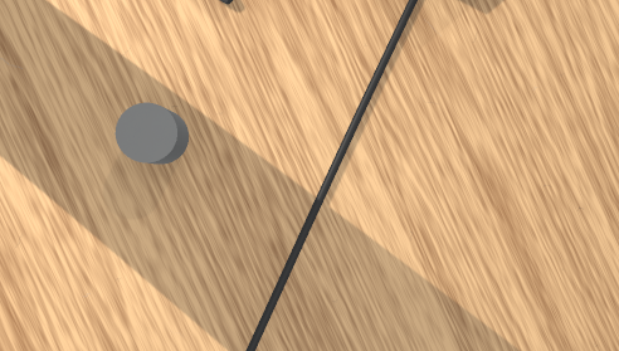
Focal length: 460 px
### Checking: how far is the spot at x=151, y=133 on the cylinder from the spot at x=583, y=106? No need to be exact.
About 27 cm apart.

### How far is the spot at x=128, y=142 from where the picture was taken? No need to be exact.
Looks like 27 cm.

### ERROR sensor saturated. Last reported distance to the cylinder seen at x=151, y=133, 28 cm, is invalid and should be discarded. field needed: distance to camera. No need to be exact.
27 cm, roughly.

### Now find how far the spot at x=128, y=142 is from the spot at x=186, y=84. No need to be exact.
Close to 5 cm.

